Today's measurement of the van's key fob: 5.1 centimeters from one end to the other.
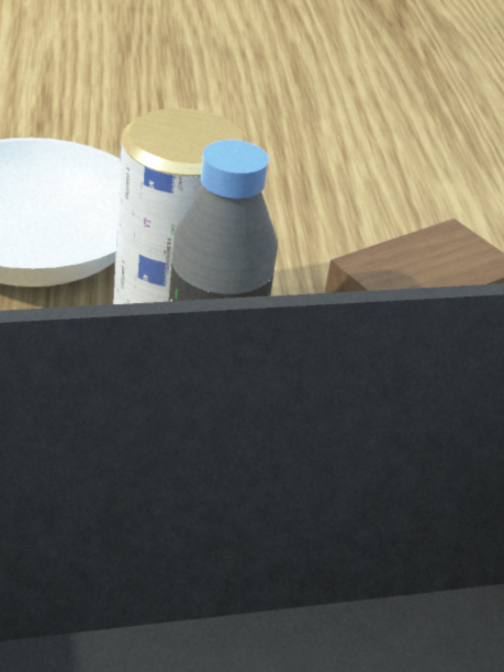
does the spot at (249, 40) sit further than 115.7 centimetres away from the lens no
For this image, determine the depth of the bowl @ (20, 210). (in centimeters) 71.5 centimetres
